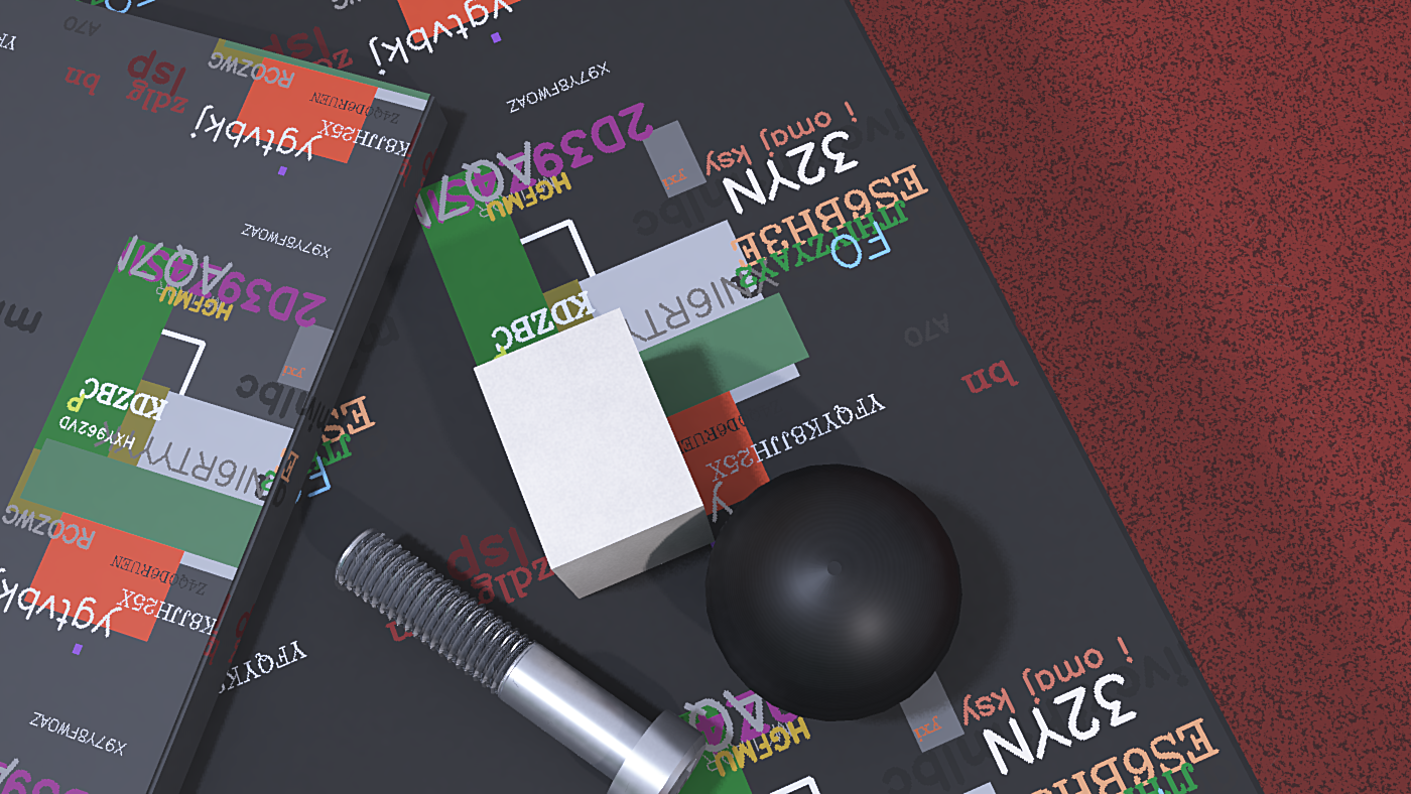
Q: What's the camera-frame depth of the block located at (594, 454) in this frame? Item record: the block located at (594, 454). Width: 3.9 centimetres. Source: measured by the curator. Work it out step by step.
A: Physical span = 3.9 cm, as given
Edges: (519, 486), (668, 424)
Apparent span = sqrt((668 - 519)**2 + (486 - 424)**2) = 161 px
Focal length ~ 1490 px
Distance from the camera = focal length * physical span / apparent span = 1490 * 3.9 / 161 = 36.1 cm
